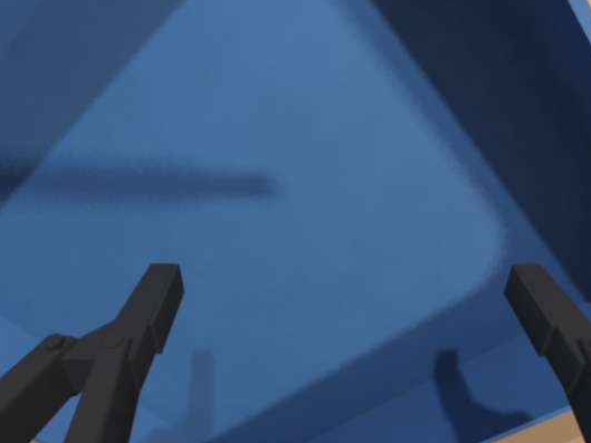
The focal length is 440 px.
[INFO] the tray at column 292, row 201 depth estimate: 20 cm
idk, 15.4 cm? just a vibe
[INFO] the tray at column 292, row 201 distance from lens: 20 cm
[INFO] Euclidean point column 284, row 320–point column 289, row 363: 3.2 cm
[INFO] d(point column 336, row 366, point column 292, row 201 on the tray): 10.9 cm
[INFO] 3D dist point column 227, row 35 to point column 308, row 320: 14.4 cm
